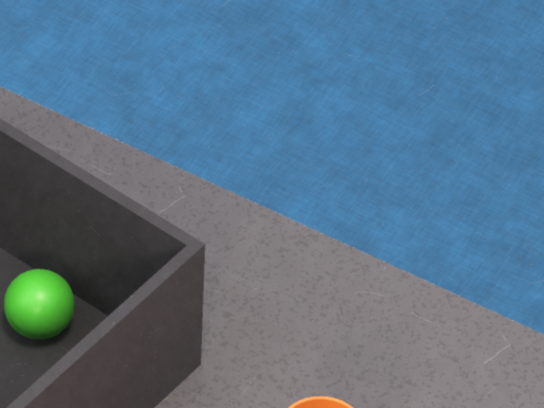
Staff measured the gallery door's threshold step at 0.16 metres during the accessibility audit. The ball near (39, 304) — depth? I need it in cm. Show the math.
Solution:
Physical span ≈ 6.5 cm
Endpoints: (4, 304), (73, 304)
Span in pixels = 73 - 4 = 69 px
Focal length ≈ 3320 px
Distance from the camera = focal length × physical span / span in pixels = 3320 × 6.5 / 69 = 312.8 cm
